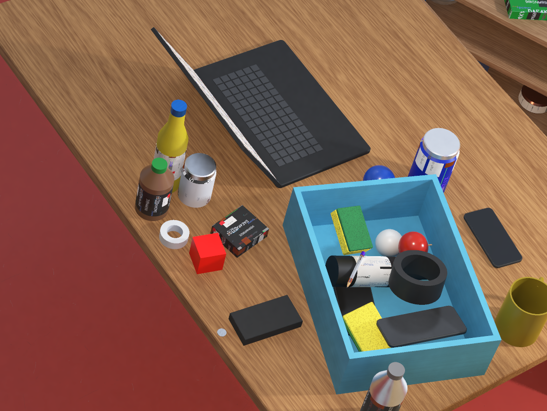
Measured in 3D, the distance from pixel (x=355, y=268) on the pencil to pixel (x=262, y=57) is 0.63 m.
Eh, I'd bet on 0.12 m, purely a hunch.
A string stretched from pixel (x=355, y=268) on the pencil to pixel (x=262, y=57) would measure 0.63 m.
